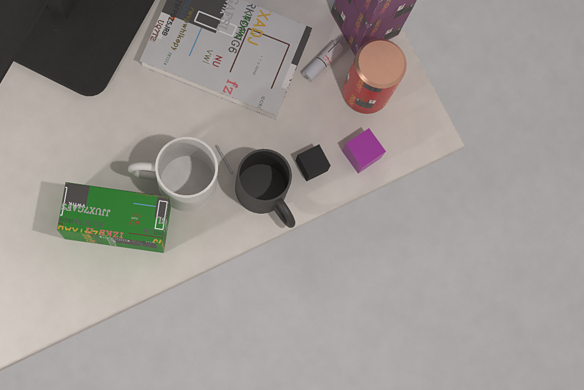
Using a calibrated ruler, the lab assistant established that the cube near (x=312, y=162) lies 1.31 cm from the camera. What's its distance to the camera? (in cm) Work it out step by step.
1.31 cm can't be right, so I'll go by the picture.
Real size ≈ 3.8 cm
Edge pixels: (299, 169), (325, 156)
Apparent size = √((325 - 299)² + (169 - 156)²) = 29 px
Focal length ≈ 990 px
Depth = focal length × real size / apparent size = 990 × 3.8 / 29 = 129.7 cm
